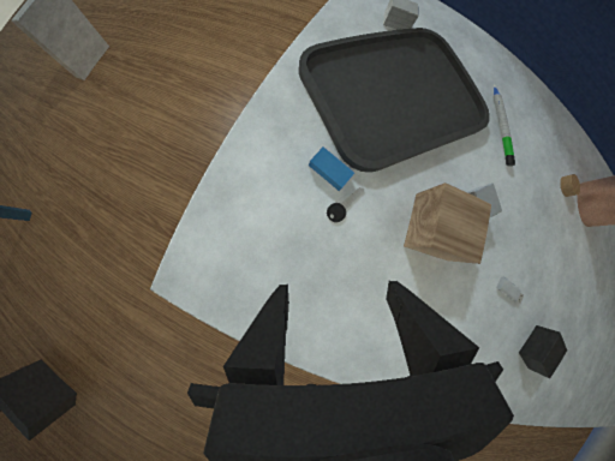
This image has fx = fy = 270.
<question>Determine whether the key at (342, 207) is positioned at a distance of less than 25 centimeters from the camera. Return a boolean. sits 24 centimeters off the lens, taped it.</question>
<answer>True</answer>
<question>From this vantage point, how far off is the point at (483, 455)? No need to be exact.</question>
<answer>110 centimeters.</answer>
